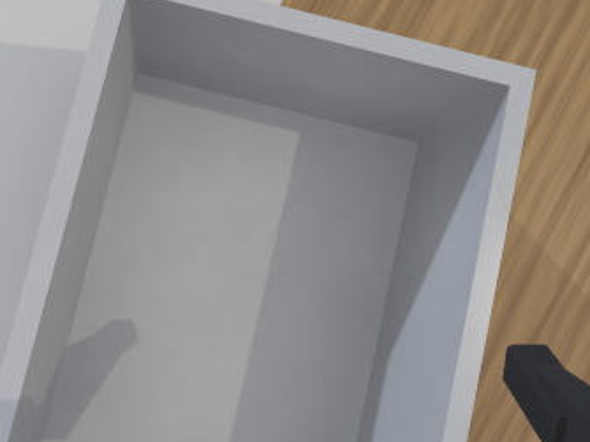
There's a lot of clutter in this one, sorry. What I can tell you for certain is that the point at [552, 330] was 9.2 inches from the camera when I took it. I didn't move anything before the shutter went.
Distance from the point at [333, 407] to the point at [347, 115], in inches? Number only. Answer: 3
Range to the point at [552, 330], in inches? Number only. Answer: 9.2
